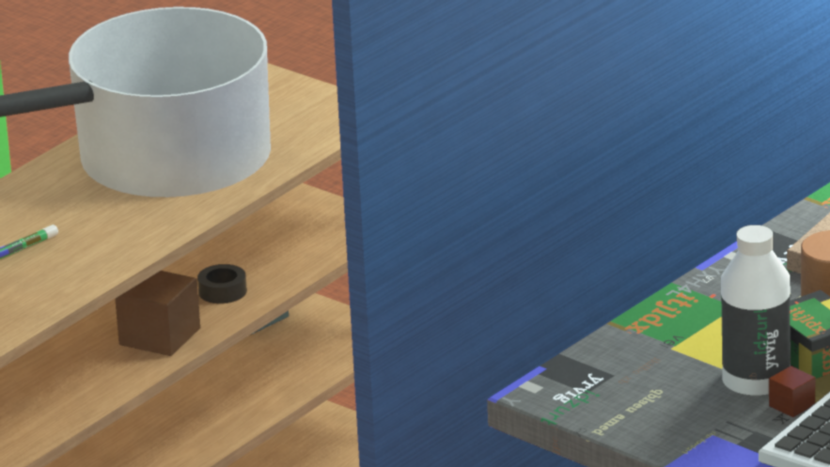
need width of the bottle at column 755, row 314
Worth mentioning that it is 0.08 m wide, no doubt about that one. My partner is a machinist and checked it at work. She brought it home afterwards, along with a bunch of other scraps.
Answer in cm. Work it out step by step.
Physical size = 8.0 cm, as given
There's nothing to calculate: the width is 8.0 cm.
